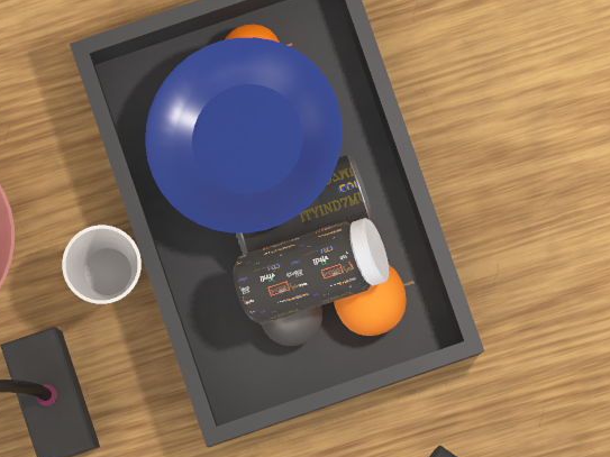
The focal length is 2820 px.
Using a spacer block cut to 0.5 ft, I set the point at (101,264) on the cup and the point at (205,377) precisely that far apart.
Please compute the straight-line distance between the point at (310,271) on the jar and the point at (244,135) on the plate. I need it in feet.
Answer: I get 0.5 ft.
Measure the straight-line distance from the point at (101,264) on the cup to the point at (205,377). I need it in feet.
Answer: According to the information above, 0.5 ft.
